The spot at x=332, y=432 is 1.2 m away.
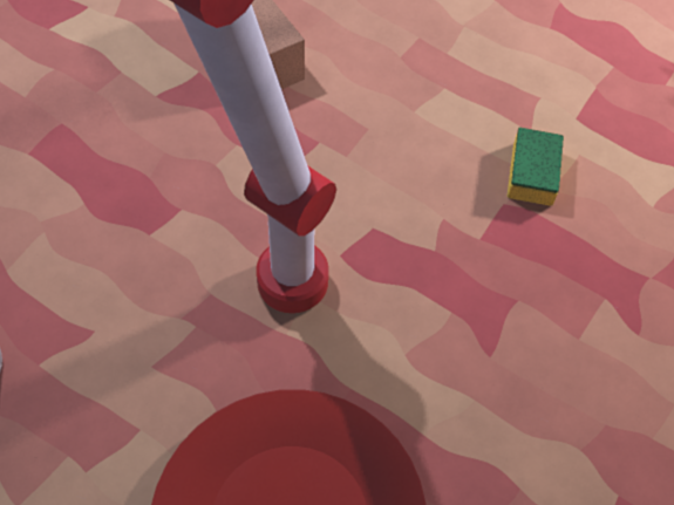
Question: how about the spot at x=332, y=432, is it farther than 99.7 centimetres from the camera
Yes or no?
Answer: Yes

